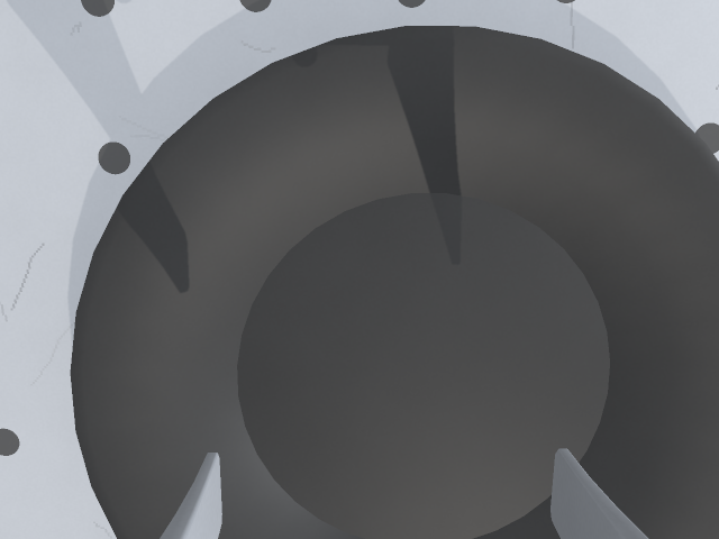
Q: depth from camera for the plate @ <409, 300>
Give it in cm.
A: 17.3
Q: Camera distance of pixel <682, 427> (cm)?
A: 17.4
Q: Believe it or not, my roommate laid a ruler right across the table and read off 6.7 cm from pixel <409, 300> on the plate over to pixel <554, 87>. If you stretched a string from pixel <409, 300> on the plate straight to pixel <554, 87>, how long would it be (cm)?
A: 6.7
